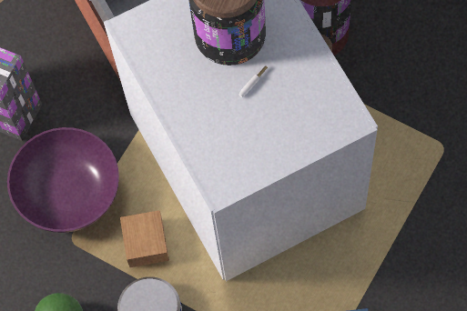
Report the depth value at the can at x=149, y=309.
1.73 m.
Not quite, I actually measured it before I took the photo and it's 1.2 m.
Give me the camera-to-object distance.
1.2 m.
